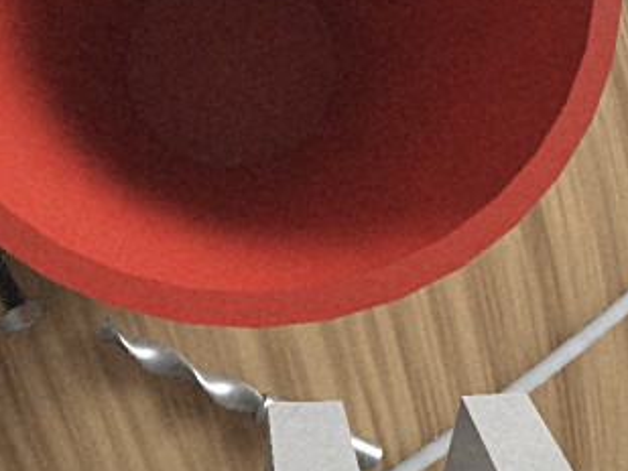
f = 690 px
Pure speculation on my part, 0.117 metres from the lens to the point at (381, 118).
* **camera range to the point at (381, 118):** 0.102 metres
